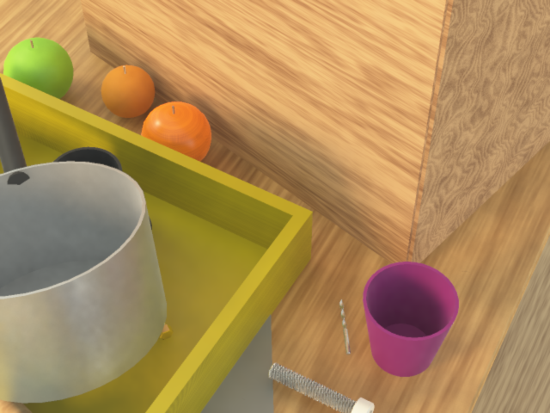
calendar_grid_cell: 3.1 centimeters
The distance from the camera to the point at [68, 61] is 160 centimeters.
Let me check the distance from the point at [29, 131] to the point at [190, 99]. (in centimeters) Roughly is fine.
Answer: 25 centimeters
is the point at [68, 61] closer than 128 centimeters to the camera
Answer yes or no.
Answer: no
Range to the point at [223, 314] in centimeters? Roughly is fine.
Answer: 125 centimeters
